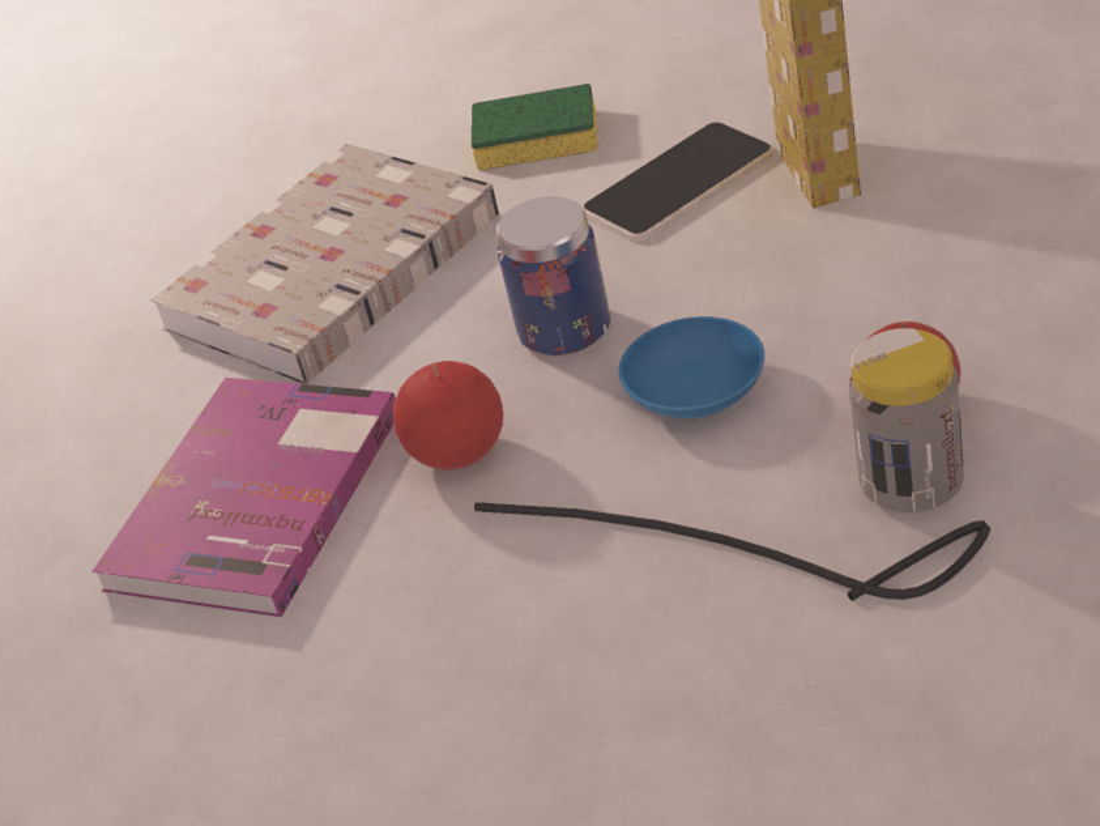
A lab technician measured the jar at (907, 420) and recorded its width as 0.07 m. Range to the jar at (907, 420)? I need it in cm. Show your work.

True size = 7.0 cm (as stated)
Opposite edges: (854, 423), (959, 417)
Size in the image = √((959 - 854)² + (423 - 417)²) = 105 px
Focal length ≈ 1950 px
Depth = focal length × true size / size in the image = 1950 × 7.0 / 105 = 130.0 cm
